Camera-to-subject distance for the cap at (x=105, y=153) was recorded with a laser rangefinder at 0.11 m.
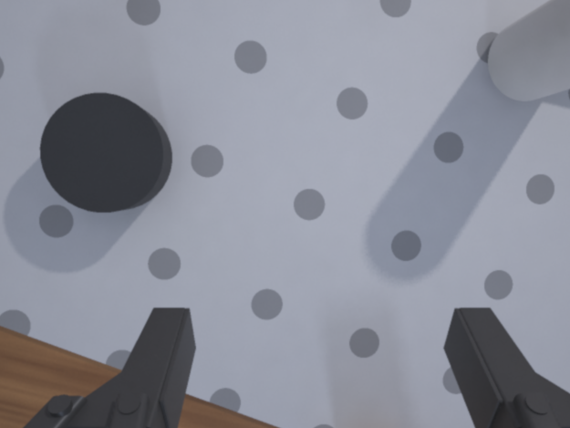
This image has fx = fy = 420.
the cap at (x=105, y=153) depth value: 0.11 m
